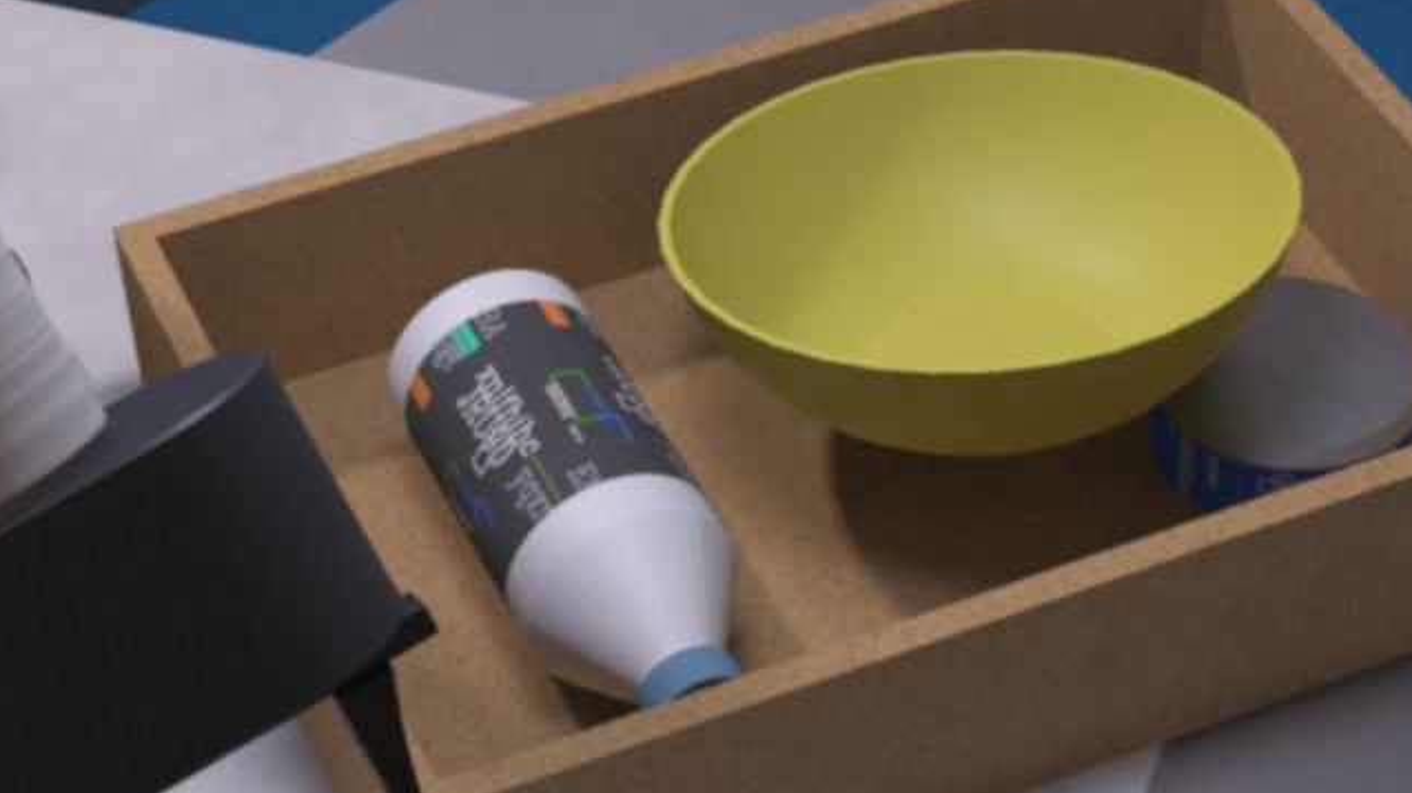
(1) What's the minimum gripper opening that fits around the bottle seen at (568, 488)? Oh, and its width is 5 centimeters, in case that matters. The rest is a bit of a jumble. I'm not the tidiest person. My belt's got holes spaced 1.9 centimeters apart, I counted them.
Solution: 5 centimeters
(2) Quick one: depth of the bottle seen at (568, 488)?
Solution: 83 centimeters
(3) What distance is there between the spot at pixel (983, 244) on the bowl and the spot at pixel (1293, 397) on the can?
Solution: 9.7 centimeters
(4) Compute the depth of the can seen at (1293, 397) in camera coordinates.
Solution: 87.9 centimeters
